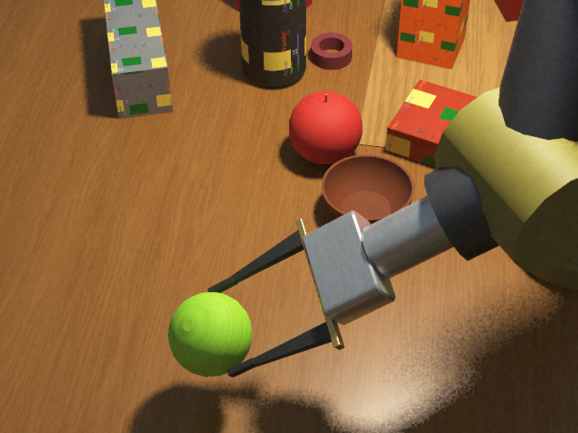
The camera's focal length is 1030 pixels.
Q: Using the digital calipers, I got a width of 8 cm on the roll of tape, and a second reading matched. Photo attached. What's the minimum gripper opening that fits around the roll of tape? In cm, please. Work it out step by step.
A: True size ≈ 8.0 cm (as stated)
So the width is 8.0 cm.
